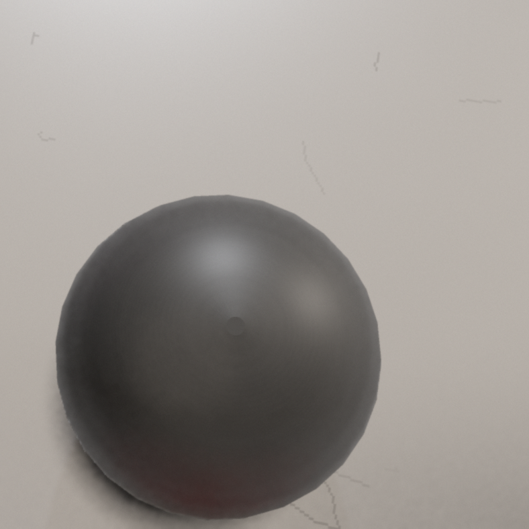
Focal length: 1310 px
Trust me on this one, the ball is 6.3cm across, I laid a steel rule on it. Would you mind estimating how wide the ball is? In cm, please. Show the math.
True size = 6.3 cm (from the question)
There's nothing to calculate: the width is 6.3 cm.
